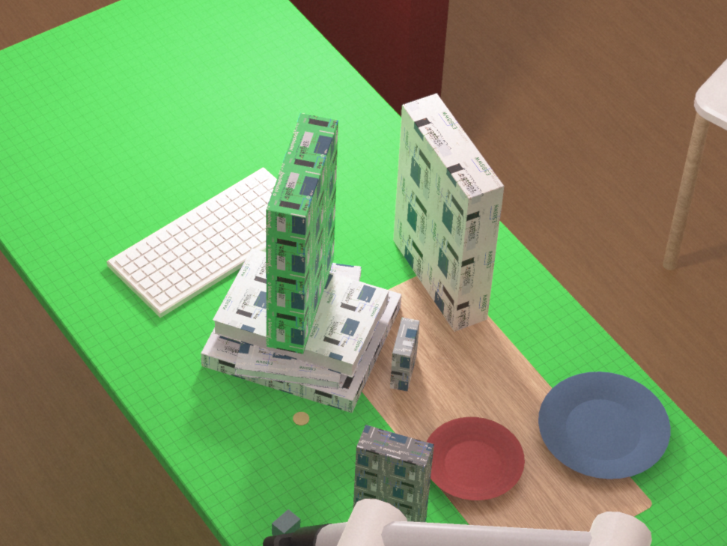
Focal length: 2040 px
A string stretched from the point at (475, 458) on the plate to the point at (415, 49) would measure 1.15 metres.
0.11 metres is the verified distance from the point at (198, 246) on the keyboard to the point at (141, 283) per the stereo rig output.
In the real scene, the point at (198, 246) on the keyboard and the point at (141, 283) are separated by 0.11 metres, point to point.
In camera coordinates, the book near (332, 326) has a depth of 2.86 metres.
